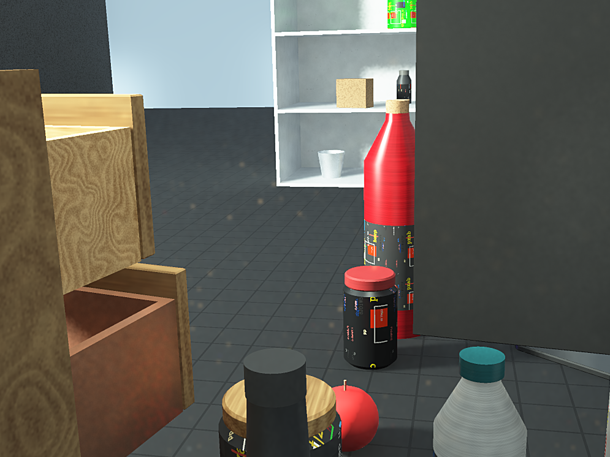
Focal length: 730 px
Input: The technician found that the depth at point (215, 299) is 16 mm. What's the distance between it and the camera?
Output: 16 mm can't be right. It looks like about 1141 mm.
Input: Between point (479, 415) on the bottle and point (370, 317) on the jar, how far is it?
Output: 380 mm
